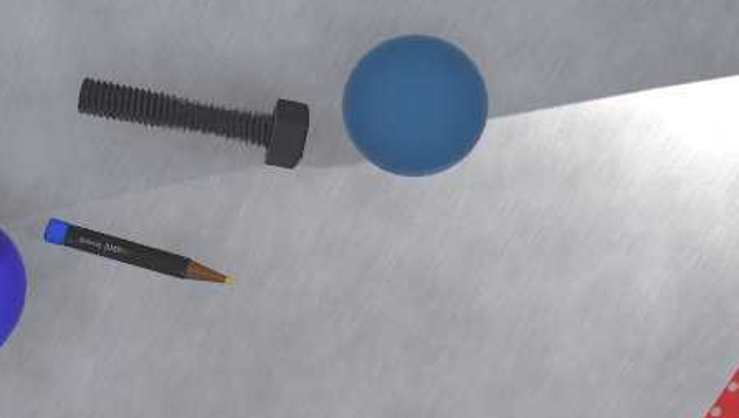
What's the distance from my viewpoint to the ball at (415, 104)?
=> 252 millimetres
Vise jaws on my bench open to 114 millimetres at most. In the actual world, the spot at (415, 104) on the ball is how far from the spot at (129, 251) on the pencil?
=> 140 millimetres
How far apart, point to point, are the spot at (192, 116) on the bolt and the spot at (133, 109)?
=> 24 millimetres
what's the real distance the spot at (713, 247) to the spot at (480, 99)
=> 158 millimetres
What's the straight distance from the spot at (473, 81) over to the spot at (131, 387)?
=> 208 millimetres
